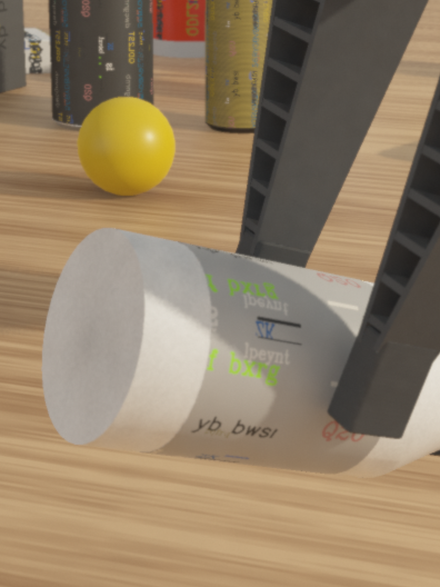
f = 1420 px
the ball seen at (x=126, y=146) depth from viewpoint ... 81cm.
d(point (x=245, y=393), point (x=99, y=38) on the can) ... 74.8cm.
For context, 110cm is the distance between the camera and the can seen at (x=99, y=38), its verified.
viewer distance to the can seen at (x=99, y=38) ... 110cm.
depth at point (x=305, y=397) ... 32cm.
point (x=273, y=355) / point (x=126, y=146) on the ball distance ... 59cm.
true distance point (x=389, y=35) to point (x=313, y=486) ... 20.6cm.
